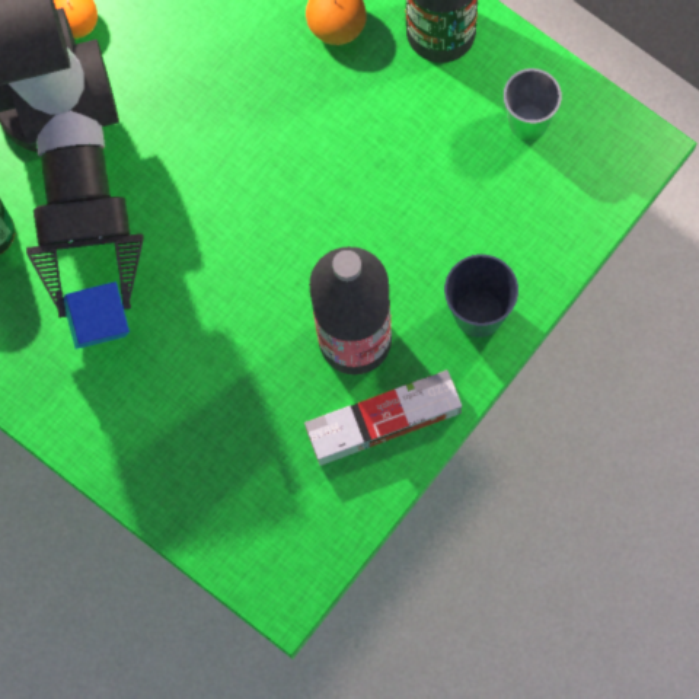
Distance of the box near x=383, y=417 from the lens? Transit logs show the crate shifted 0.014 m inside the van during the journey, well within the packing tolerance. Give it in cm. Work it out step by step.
True size ≈ 17.8 cm
Opposite edges: (312, 443), (454, 391)
Size in pixels = √((454 − 312)² + (443 − 391)²) = 151 px
Focal length ≈ 2130 px
Depth = focal length × true size ÷ size in pixels = 2130 × 17.8 ÷ 151 = 251.1 cm
